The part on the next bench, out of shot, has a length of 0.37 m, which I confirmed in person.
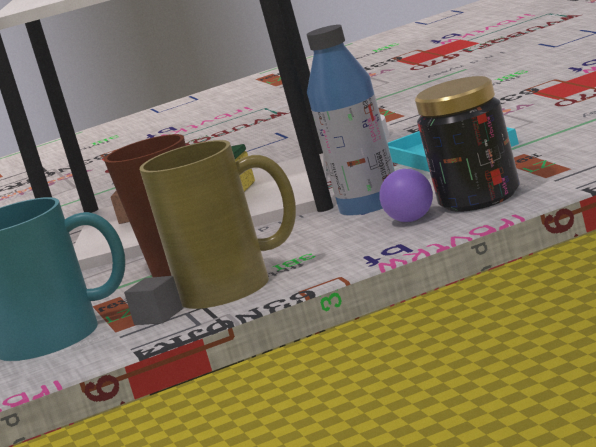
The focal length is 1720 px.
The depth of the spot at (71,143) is 1.65 m.
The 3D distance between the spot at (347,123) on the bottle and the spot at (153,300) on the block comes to 0.24 m.
